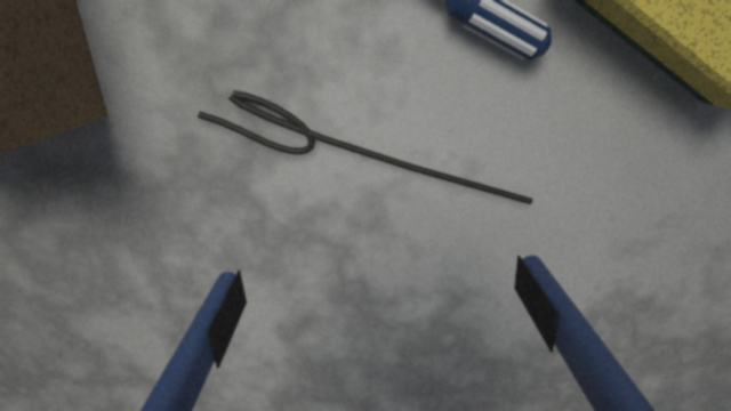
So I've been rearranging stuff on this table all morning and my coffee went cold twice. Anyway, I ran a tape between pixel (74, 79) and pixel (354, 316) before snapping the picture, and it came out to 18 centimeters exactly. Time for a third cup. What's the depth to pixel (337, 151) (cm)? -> 20.1
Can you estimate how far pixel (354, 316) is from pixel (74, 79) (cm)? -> 18
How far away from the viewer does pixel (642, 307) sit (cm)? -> 23.9
